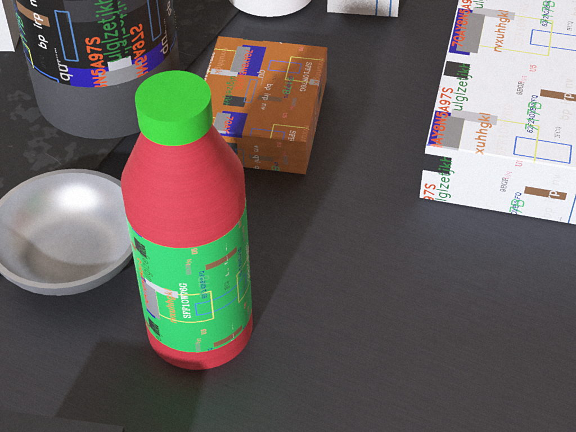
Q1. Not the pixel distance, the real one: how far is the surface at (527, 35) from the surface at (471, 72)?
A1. About 4.8 cm

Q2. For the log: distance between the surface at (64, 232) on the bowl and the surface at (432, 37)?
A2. About 27 cm

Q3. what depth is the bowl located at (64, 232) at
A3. About 57.9 cm

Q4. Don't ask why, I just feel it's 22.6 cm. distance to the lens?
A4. About 57.9 cm

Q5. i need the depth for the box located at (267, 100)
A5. About 61.5 cm

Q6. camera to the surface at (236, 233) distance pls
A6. About 47.1 cm

